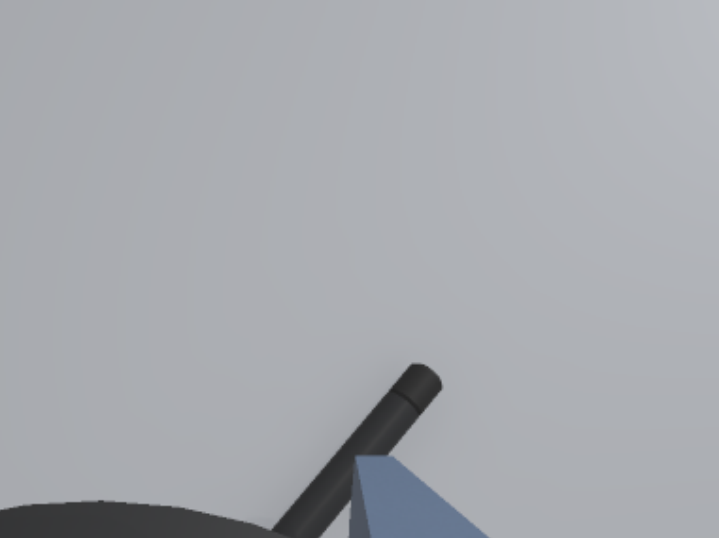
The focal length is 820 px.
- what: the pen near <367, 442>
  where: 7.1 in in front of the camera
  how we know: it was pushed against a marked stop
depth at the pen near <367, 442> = 7.1 in
